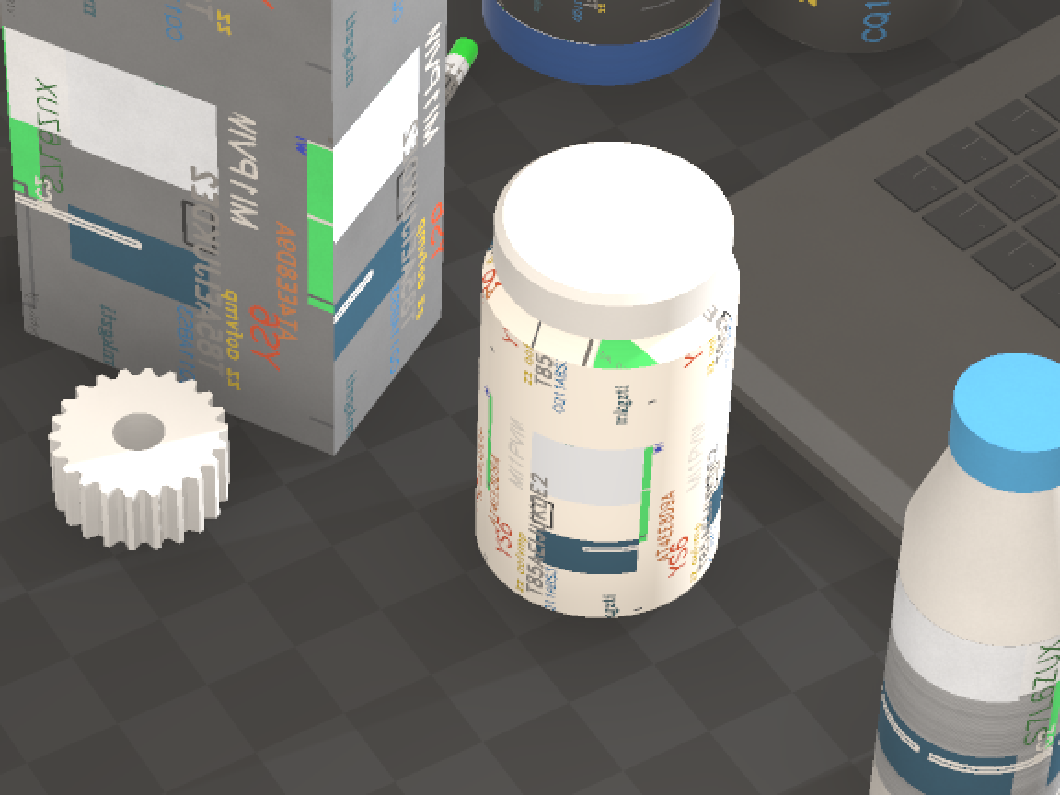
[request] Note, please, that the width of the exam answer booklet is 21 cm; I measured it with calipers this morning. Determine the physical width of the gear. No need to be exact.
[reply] 4 cm
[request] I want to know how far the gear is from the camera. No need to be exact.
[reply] 107 cm
